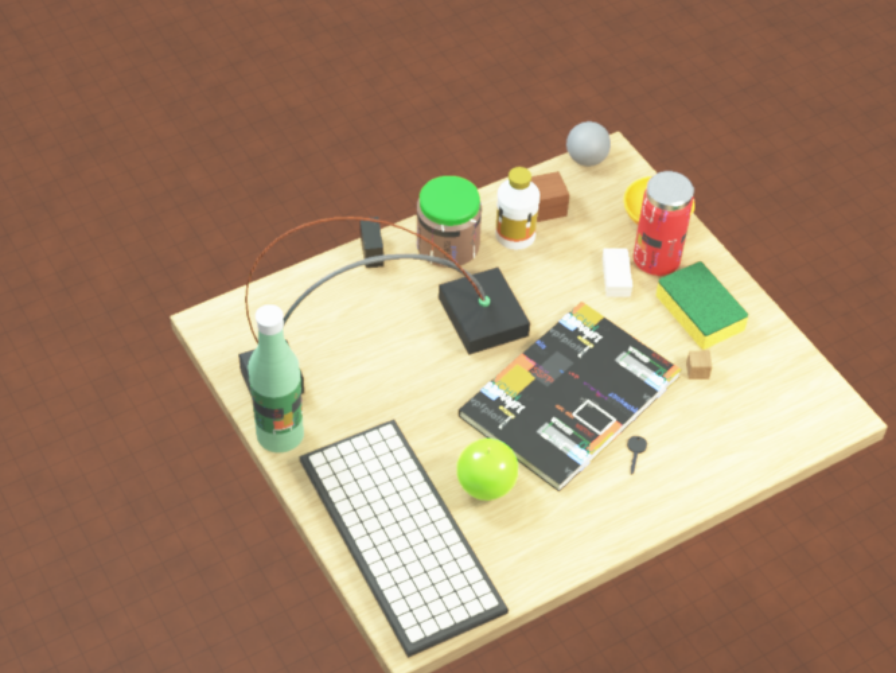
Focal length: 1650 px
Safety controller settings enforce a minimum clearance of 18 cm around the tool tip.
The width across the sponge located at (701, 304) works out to 8 cm.
